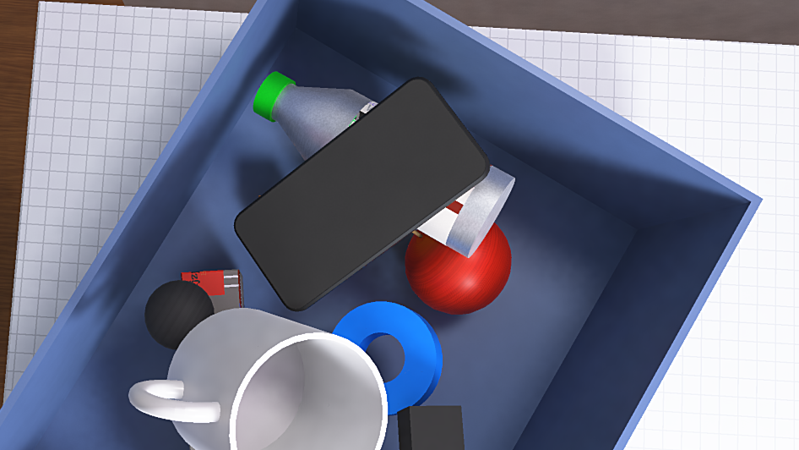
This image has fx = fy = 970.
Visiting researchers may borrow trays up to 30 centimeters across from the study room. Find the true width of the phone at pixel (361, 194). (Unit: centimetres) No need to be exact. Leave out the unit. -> 7
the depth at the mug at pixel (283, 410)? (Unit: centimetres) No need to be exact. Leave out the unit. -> 59
